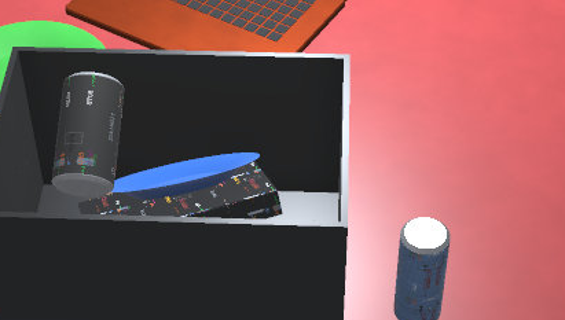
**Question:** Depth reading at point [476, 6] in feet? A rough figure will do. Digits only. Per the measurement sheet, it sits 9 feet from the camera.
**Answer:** 9

